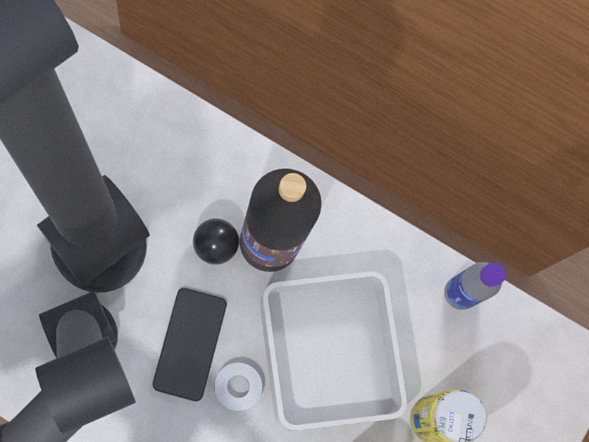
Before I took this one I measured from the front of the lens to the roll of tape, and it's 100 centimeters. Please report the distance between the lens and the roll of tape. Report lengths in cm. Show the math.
Distance from the camera = 100.0 cm (given)
So the depth is 100.0 cm.
